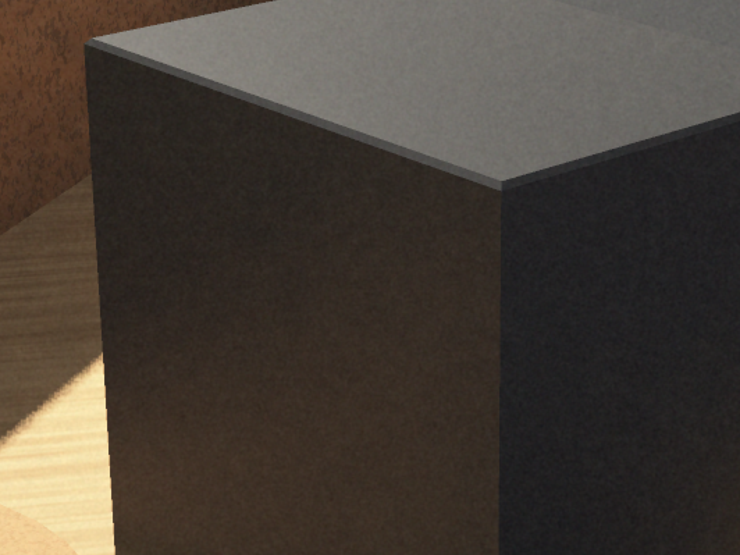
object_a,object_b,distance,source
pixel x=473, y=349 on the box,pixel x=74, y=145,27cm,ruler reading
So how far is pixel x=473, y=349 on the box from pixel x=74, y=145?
27cm
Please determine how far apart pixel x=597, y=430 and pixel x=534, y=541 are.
about 1.6cm
